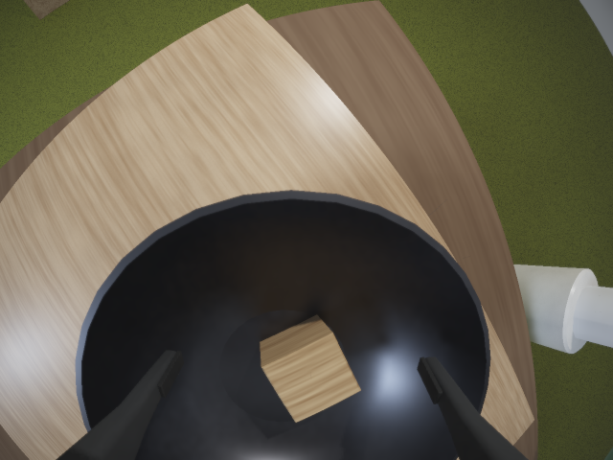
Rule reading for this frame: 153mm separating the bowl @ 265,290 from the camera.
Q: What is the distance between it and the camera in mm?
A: The camera is 153mm from the bowl @ 265,290.
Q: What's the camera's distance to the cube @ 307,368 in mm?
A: 122mm from the camera.
